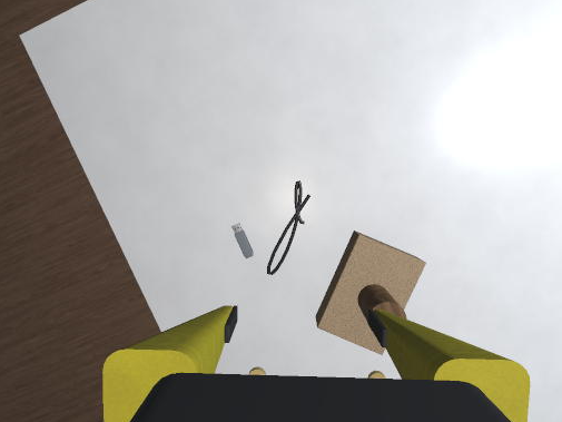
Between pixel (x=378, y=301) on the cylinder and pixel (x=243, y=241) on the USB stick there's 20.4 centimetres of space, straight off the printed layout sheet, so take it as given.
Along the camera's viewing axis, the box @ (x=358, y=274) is 41.6 centimetres out.
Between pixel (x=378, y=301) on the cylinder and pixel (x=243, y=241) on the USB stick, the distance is 20.4 centimetres.
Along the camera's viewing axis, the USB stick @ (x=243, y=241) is 45 centimetres out.
